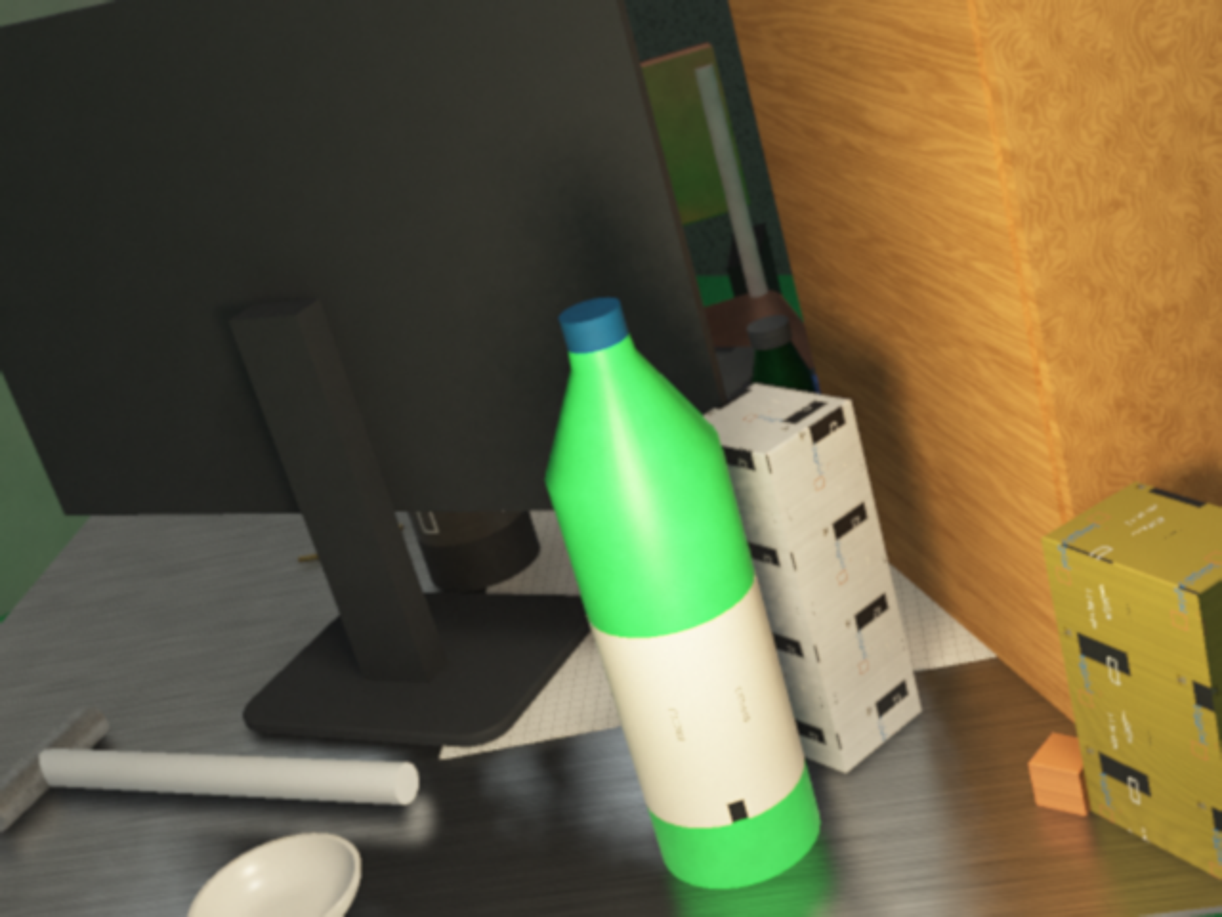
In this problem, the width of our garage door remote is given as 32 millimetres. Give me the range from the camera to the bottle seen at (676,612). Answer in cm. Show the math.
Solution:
True size ≈ 8.5 cm
Opposite edges: (589, 617), (753, 566)
Size in the image = sqrt((753 - 589)^2 + (617 - 566)^2) = 172 px
Focal length ≈ 1730 px
Depth = focal length * true size / size in the image = 1730 * 8.5 / 172 = 85.5 cm
